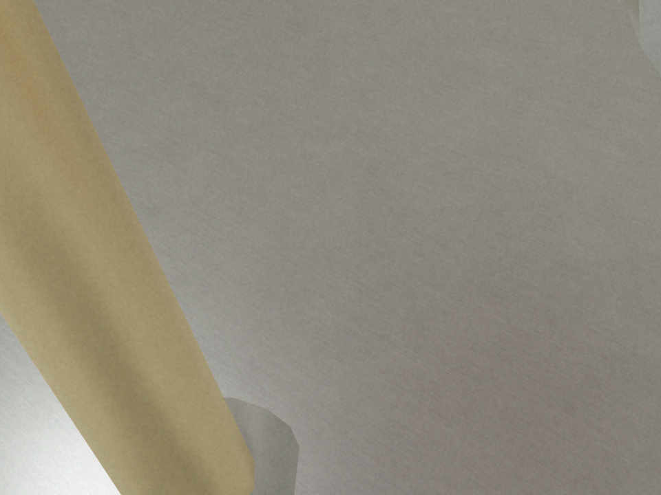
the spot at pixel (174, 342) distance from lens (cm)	49.4
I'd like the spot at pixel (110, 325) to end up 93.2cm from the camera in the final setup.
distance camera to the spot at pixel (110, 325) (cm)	45.5
